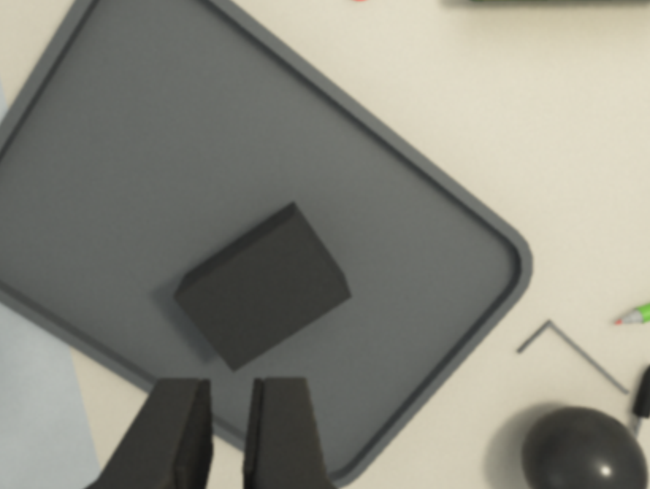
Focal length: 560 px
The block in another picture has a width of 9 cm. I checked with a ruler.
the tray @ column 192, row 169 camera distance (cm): 30
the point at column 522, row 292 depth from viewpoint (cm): 32
